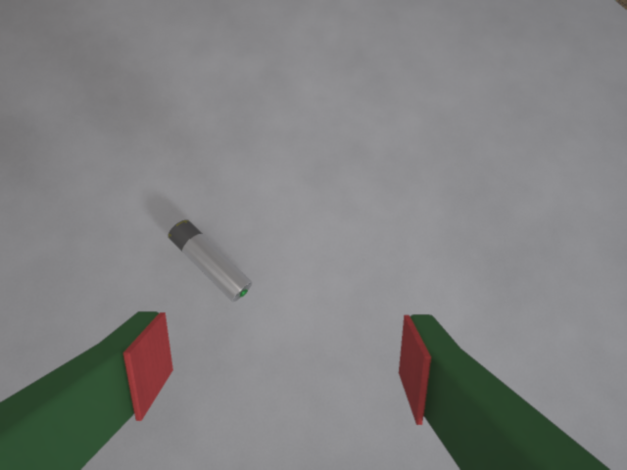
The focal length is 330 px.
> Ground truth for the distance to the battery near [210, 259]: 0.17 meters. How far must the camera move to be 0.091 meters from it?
0.079 meters
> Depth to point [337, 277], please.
0.185 meters
